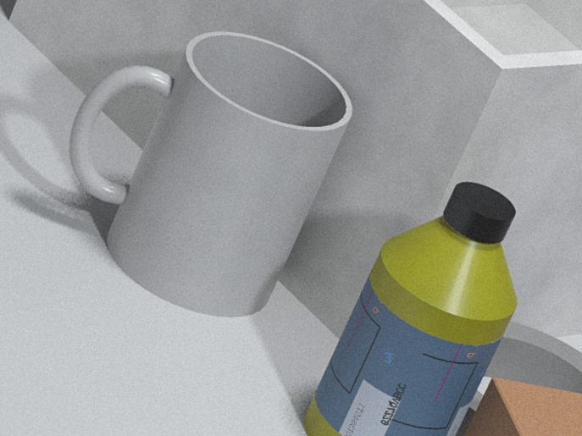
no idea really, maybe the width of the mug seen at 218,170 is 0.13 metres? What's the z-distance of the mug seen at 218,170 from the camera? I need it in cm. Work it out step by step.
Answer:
Physical size: about 11.7 cm
Endpoints: (79, 108), (307, 210)
Apparent size = sqrt((307 - 79)^2 + (210 - 108)^2) = 250 px
Focal length: about 3980 px
Depth = focal length * physical size / apparent size = 3980 * 11.7 / 250 = 186.3 cm
